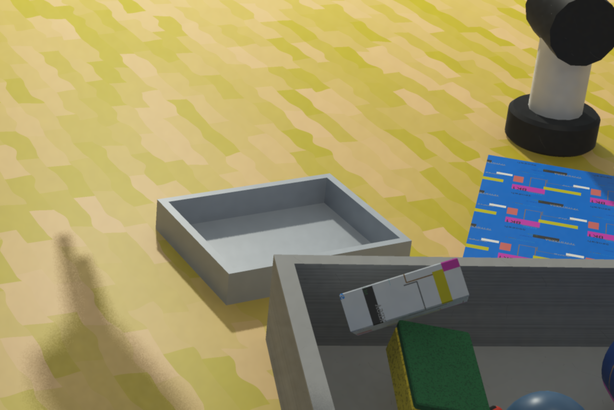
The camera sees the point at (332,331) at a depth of 1106mm.
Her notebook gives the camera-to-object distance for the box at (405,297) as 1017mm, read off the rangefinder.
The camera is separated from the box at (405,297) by 1017mm.
